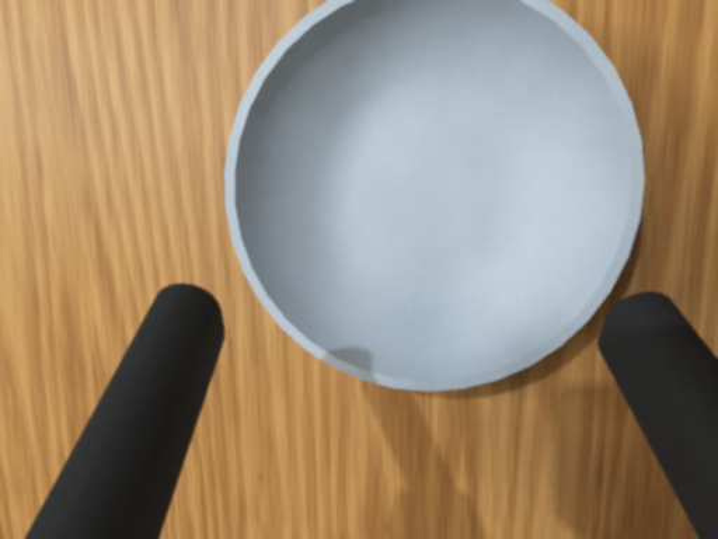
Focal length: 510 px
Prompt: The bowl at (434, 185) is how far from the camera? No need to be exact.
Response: 0.16 meters

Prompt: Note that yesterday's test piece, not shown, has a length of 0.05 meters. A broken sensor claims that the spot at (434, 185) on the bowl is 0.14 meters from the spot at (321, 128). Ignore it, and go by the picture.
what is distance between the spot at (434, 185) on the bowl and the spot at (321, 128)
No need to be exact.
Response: 0.04 meters

